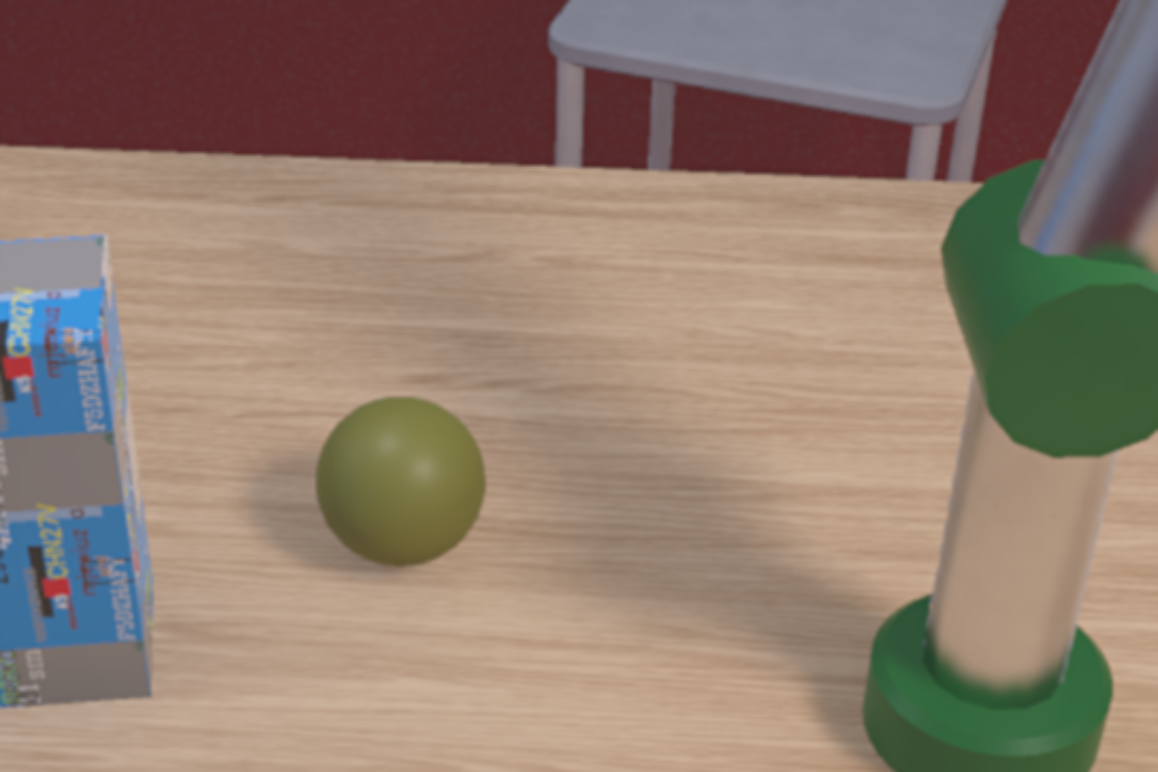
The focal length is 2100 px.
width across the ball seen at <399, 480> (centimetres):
6.4
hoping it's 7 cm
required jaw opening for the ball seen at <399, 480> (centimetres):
6.4
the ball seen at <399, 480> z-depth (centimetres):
78.9
